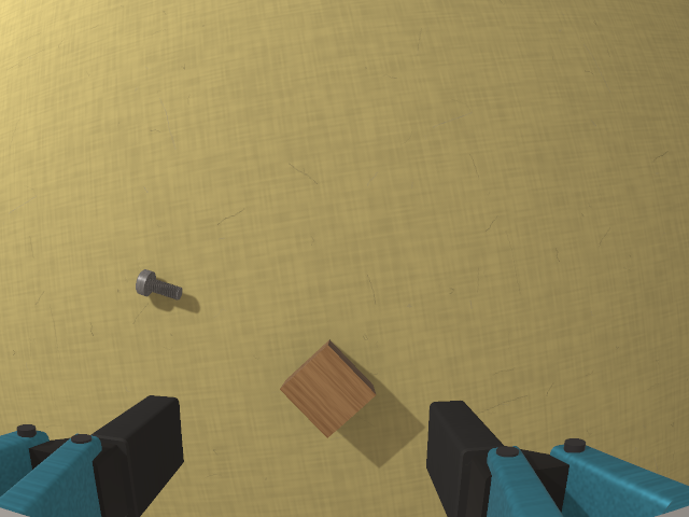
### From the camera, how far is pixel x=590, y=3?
The depth is 27.2 centimeters.

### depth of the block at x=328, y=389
Roughly 22.8 centimeters.

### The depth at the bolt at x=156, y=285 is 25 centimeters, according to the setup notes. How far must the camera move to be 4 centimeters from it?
That comes to 21 centimeters.

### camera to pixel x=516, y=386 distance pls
That's 25.7 centimeters.

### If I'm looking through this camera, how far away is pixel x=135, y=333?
The camera is 25.9 centimeters from pixel x=135, y=333.

